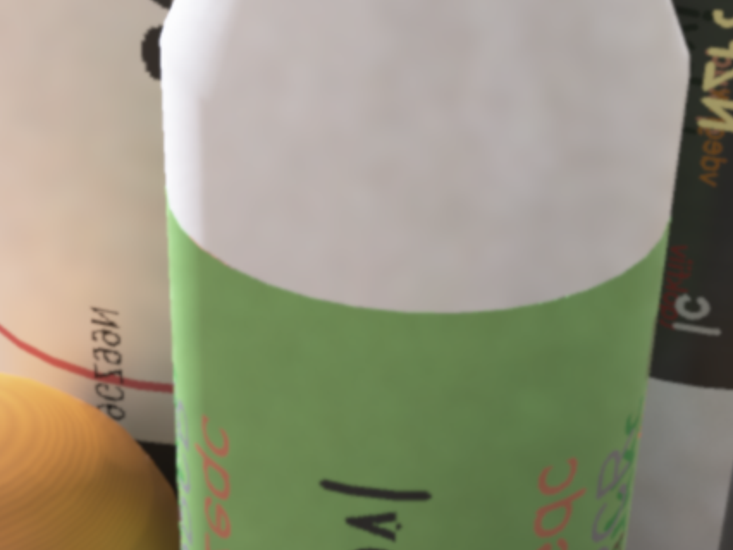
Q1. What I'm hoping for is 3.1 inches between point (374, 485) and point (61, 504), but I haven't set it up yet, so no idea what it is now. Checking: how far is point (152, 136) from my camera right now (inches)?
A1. 8.9

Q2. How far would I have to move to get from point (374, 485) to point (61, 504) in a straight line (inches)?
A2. 2.2

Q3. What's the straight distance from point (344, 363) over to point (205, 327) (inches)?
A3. 0.7

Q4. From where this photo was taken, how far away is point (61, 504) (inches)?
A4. 8.3

